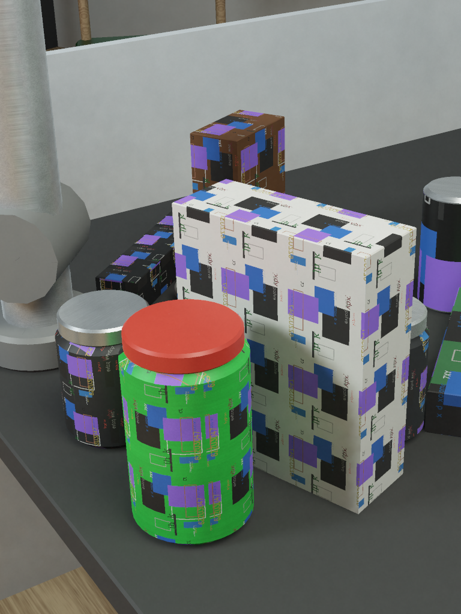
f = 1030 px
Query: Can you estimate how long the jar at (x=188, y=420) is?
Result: 16.8 cm
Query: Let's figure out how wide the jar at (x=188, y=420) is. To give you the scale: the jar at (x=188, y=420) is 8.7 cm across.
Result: 8.7 cm
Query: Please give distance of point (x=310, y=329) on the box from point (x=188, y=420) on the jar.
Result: 10.9 cm
